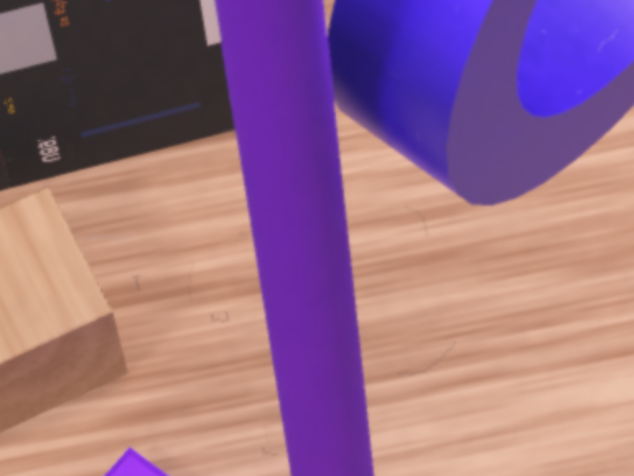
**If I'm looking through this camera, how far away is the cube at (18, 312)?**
About 84 centimetres from the camera.

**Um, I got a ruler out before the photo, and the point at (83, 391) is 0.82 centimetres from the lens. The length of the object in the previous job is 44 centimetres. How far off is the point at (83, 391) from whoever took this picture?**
0.82 centimetres can't be right. It looks like about 87 centimetres.

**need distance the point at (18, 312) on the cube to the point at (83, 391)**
That's roughly 4 centimetres.

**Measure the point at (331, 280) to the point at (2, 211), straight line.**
About 25 centimetres, straight-line.

